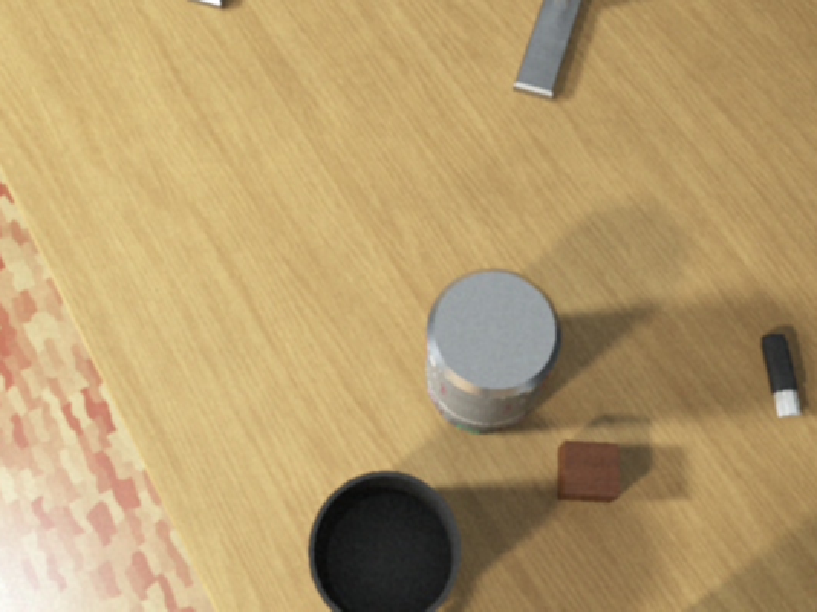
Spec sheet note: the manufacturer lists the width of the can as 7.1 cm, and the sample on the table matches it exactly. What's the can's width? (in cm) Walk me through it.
Actual size ≈ 7.1 cm (from the question)
No estimate is needed, so the answer is 7.1 cm.
